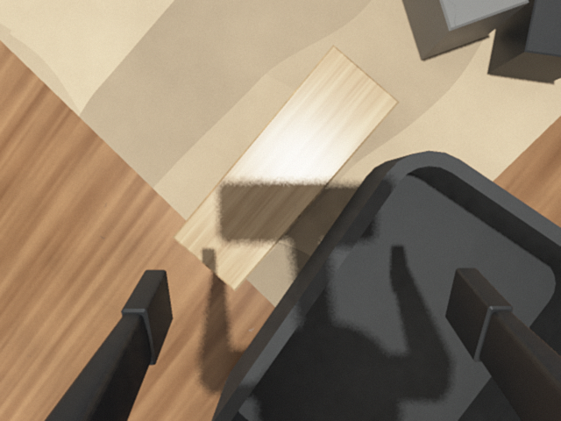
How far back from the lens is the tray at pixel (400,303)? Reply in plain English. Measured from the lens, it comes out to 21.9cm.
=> The tray at pixel (400,303) is at a depth of 21.9cm.
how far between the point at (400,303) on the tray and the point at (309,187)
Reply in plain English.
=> Measured in 3D, the distance from the point at (400,303) on the tray to the point at (309,187) is 9.2cm.
